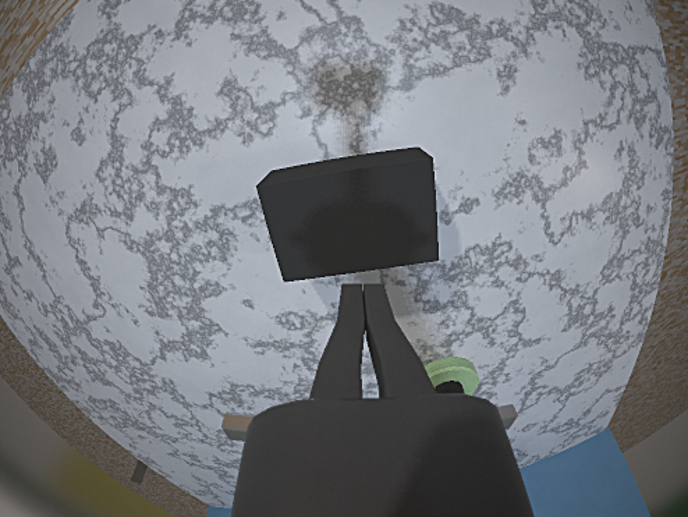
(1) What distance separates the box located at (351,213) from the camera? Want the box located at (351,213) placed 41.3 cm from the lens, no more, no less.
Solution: The z-distance from the camera to the box located at (351,213) is 23.5 cm.
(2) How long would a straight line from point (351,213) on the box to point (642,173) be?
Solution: The distance from point (351,213) on the box to point (642,173) is 35.6 cm.
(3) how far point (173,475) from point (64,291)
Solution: The distance from point (173,475) to point (64,291) is 62.3 cm.
